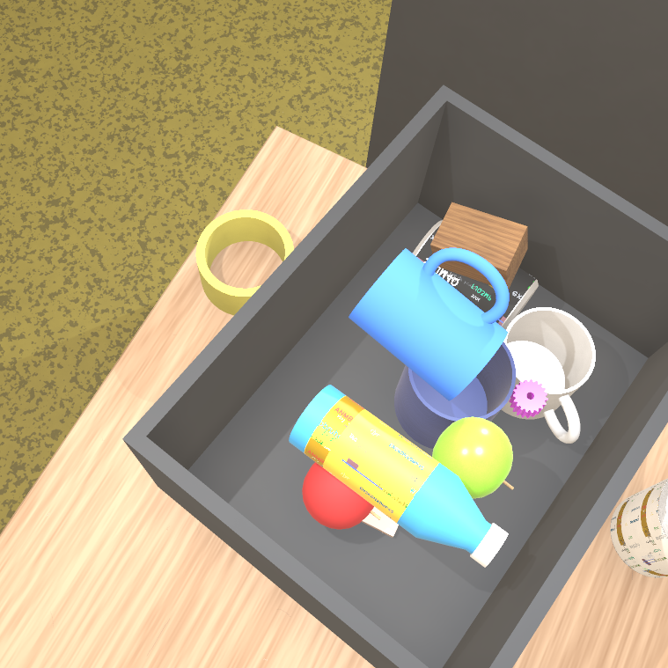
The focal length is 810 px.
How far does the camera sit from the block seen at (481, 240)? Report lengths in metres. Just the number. 0.697
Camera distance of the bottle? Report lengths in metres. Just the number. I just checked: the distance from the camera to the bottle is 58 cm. 0.58
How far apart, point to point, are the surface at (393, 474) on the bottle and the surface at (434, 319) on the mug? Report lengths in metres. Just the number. 0.12
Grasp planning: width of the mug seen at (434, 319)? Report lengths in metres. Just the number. 0.103
